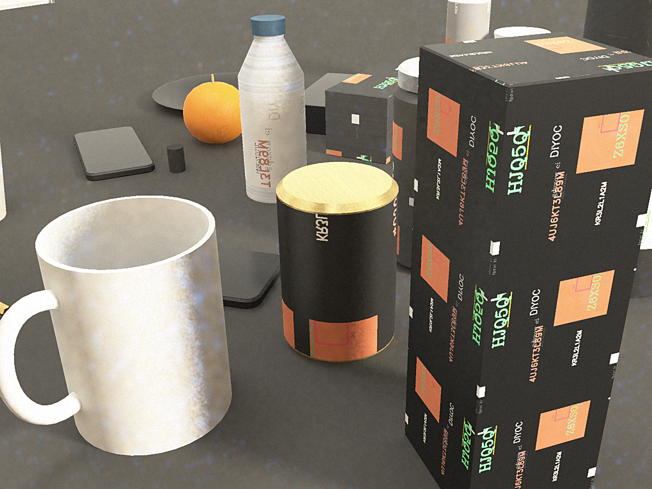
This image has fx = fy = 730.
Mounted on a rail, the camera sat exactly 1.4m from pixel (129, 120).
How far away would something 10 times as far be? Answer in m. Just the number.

14

